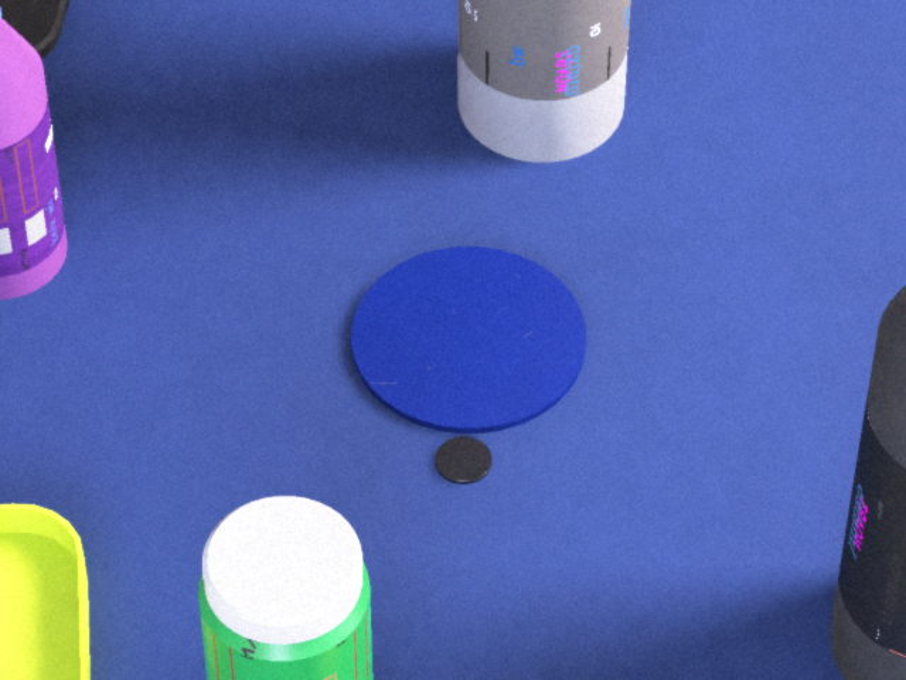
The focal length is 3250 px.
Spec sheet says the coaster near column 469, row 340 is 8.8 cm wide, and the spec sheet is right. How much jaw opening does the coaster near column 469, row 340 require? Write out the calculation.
Actual size = 8.8 cm, as given
So the width is 8.8 cm.
